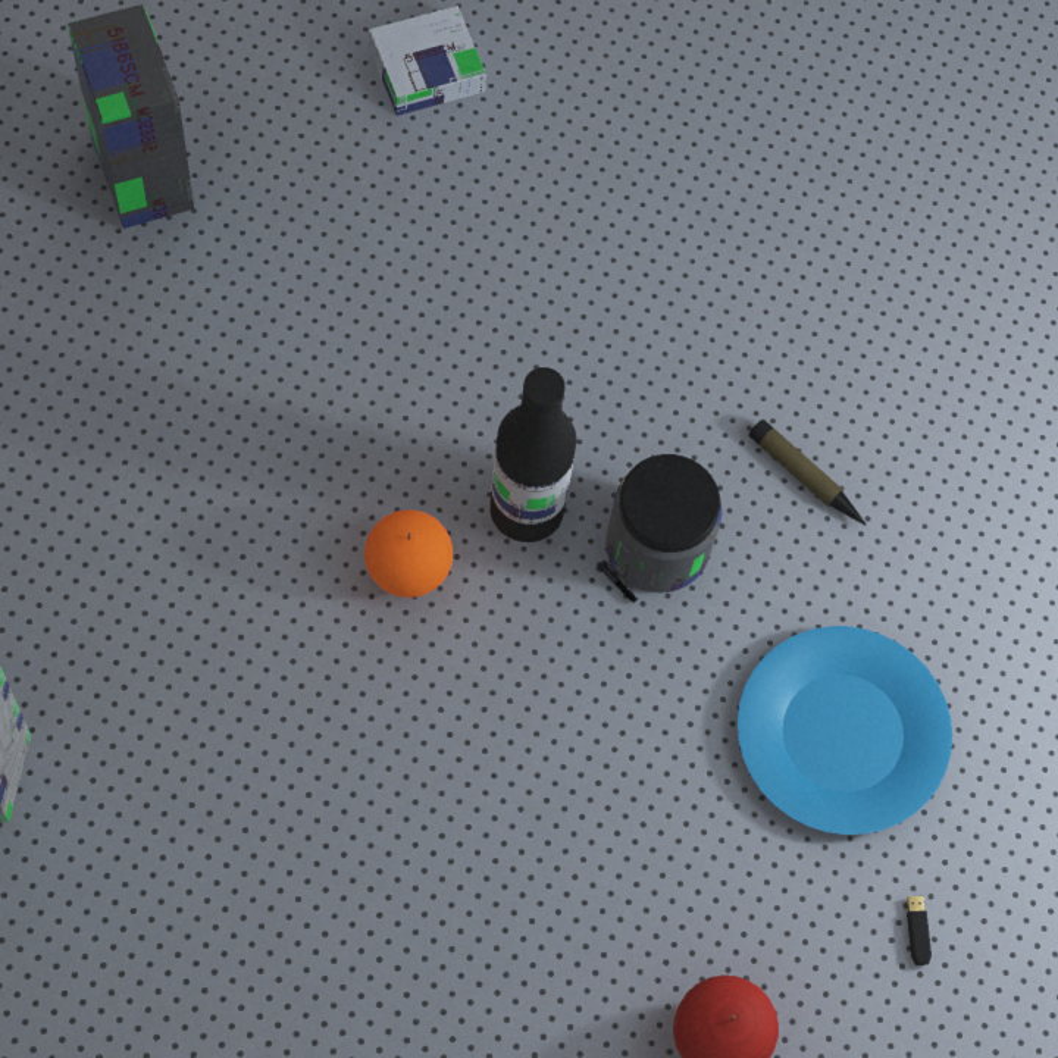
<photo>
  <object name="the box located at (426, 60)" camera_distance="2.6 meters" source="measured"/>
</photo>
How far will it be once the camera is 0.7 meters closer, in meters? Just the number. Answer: 1.9
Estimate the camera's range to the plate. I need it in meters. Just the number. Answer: 2.41
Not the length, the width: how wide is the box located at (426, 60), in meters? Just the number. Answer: 0.1
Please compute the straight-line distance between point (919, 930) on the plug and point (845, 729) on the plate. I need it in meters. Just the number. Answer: 0.21
